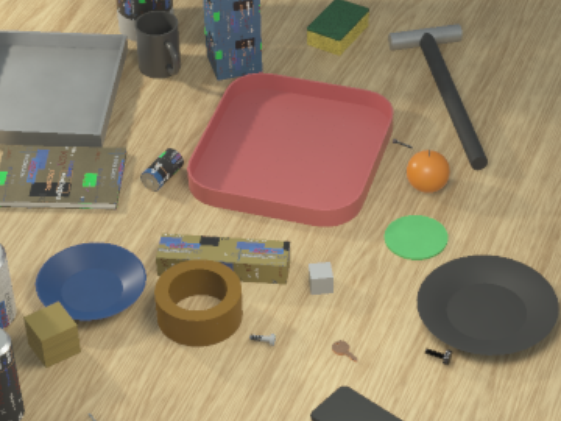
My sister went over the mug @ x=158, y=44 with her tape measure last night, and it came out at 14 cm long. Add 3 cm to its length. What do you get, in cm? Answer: It works out to 17 cm.
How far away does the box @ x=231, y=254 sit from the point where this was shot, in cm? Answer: Depth: 298 cm.
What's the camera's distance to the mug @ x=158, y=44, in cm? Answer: The depth is 336 cm.
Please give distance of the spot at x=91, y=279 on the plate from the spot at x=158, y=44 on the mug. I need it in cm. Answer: It comes to 60 cm.
